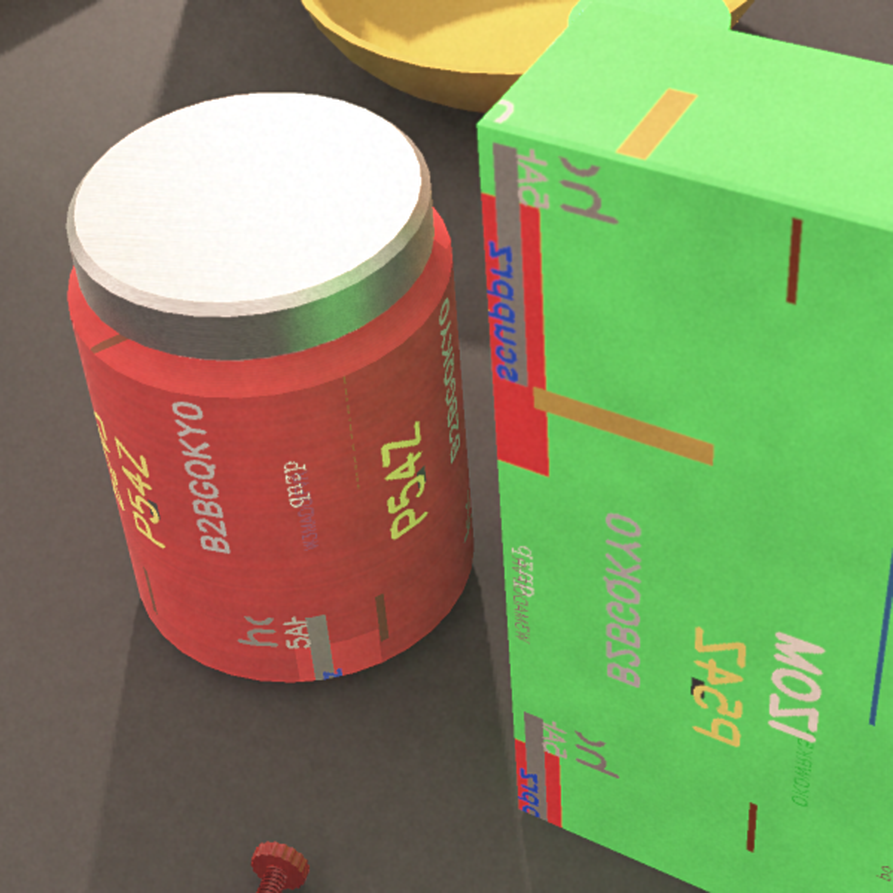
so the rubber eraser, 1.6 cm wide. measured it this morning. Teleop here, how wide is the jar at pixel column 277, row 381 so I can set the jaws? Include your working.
Distance ≈ 41.5 cm
Opposite edges: (93, 402), (460, 373)
Size in the image = √((460 - 93)² + (402 - 373)²) = 368 px
Focal length ≈ 1960 px
Real size = distance × size in the image / focal length = 41.5 × 368 / 1960 = 7.8 cm
